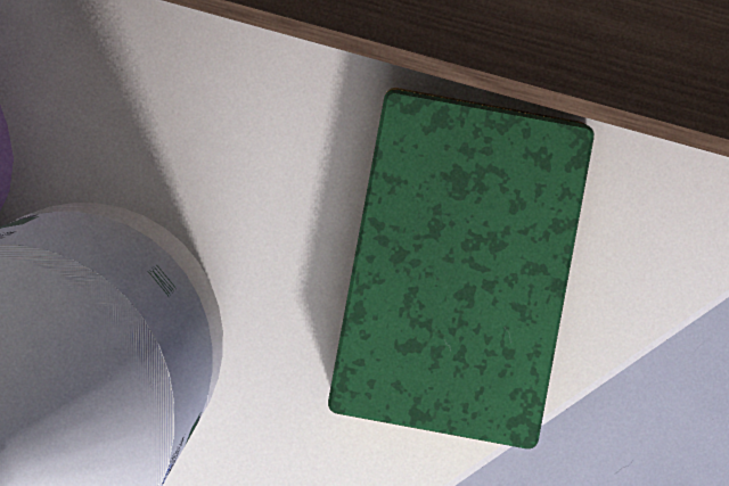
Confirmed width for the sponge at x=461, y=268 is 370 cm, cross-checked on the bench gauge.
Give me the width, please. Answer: That 370 cm doesn't fit this picture. I'd estimate 5.6 cm.
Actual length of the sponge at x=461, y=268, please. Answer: 8.6 cm
